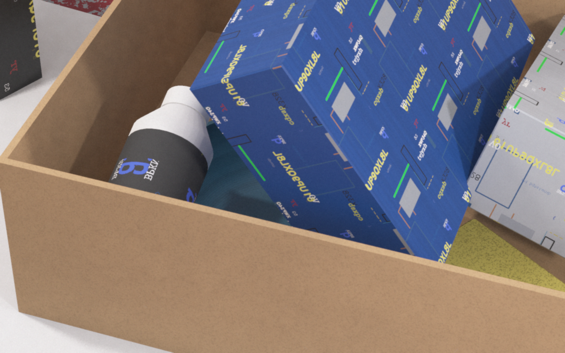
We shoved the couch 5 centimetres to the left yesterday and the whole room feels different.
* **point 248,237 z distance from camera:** 97.8 centimetres
